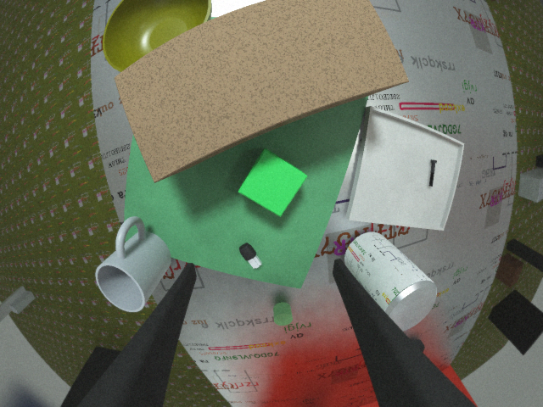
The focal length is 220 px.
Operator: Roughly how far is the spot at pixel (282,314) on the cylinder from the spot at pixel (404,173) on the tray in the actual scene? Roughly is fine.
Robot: 0.25 m
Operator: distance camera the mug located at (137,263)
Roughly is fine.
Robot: 0.2 m
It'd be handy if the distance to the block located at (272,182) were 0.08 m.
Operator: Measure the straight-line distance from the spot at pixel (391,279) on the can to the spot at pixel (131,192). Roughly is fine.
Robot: 0.31 m
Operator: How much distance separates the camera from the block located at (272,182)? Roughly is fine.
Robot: 0.2 m
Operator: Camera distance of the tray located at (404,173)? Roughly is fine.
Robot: 0.24 m
